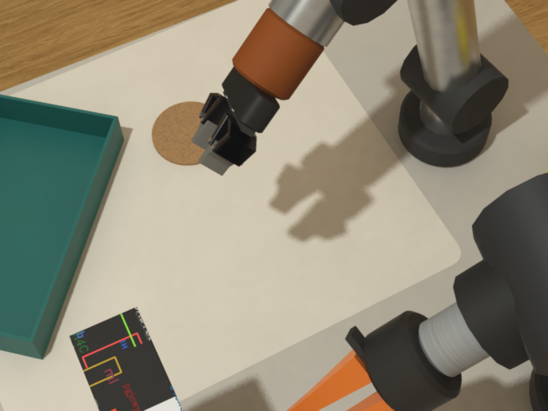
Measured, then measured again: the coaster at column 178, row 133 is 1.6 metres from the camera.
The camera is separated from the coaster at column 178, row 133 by 1.6 metres.
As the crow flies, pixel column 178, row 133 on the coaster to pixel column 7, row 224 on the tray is 0.3 metres.
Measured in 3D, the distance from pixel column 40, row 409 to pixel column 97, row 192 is 0.333 metres.
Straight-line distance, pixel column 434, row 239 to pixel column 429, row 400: 0.54 metres.
